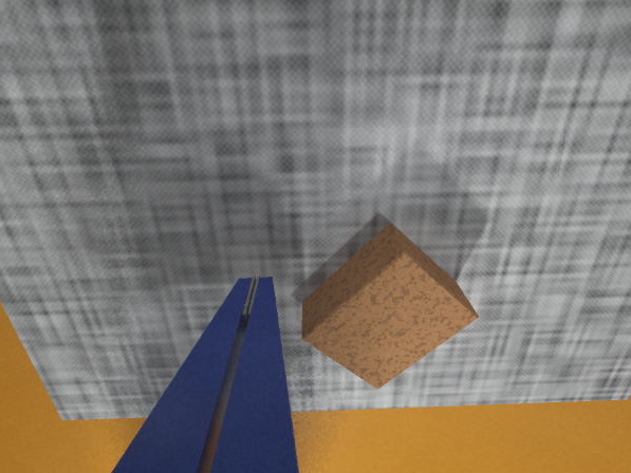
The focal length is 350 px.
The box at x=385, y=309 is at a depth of 157 mm.
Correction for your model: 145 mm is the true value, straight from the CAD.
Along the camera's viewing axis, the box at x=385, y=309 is 145 mm out.
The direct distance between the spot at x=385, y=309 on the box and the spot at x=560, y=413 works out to 168 mm.
